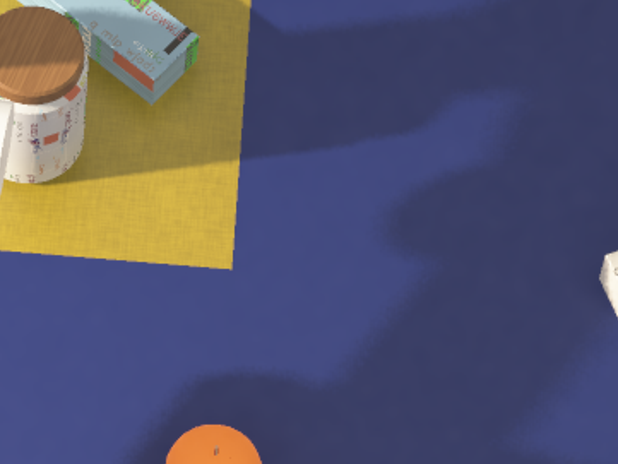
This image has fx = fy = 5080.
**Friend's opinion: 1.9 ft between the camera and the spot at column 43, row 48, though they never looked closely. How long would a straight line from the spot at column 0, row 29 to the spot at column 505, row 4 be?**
1.2 ft

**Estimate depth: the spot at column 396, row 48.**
11.4 ft

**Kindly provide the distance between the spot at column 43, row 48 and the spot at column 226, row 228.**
0.6 ft

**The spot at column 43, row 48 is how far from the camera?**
10.8 ft

